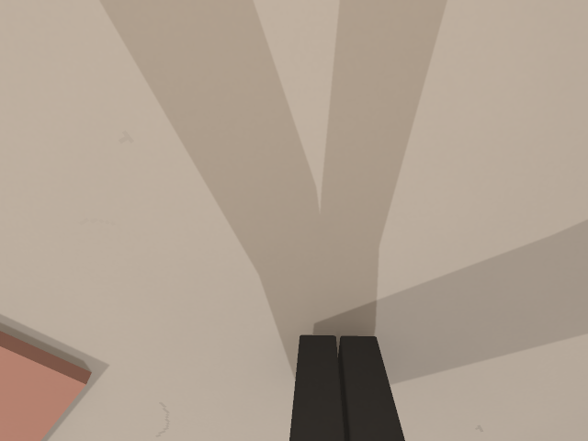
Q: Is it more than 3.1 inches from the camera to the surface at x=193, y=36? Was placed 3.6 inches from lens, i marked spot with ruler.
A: Yes.
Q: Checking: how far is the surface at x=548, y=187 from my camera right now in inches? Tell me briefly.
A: 4.2 inches from the camera.
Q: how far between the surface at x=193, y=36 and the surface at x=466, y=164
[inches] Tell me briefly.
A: 2.4 inches
